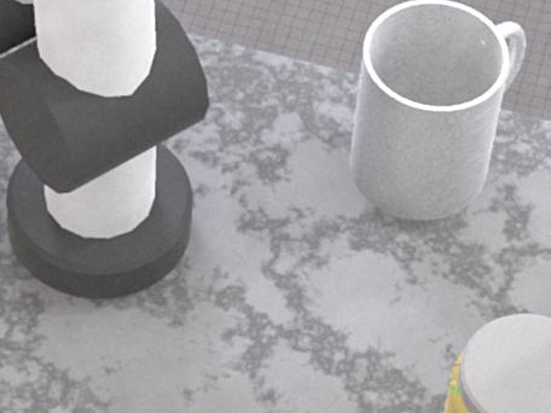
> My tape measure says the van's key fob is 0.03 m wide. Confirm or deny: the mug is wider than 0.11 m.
no
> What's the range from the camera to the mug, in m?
1.58 m
